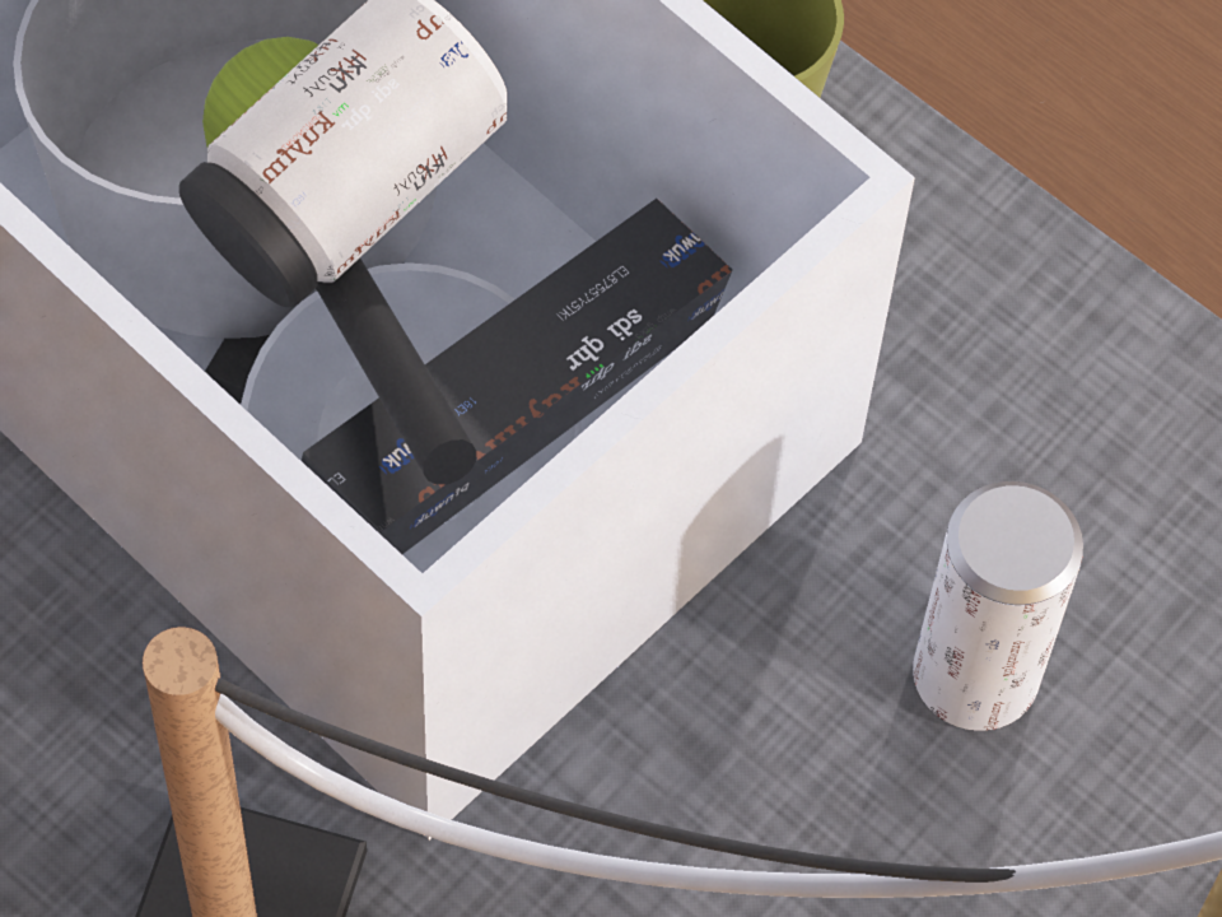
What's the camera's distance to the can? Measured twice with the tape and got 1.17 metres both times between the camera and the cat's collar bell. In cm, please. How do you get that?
Actual size ≈ 5.2 cm
Opposite edges: (931, 589), (1059, 623)
Size in pixels = sqrt((1059 - 931)^2 + (623 - 589)^2) = 132 px
Focal length ≈ 3720 px
Depth = focal length * actual size / size in pixels = 3720 * 5.2 / 132 = 146.5 cm
